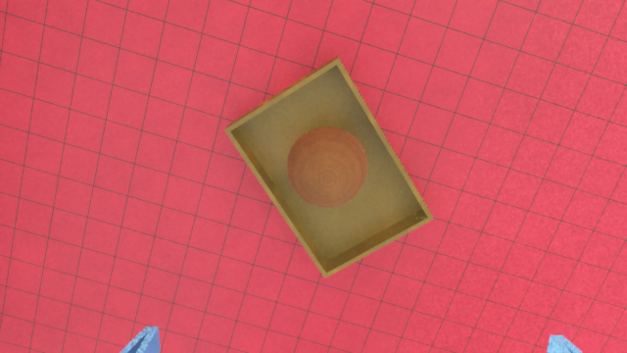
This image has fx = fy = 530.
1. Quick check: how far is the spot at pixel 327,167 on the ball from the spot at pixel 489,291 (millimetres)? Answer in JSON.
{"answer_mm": 143}
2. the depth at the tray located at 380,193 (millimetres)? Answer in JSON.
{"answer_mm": 305}
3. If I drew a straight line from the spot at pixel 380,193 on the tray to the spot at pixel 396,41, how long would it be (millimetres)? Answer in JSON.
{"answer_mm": 85}
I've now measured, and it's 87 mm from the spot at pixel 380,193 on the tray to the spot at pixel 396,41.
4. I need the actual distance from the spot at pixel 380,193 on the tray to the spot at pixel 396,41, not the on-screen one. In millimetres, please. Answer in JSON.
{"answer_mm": 87}
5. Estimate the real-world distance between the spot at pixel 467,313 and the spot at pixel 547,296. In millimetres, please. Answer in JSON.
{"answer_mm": 50}
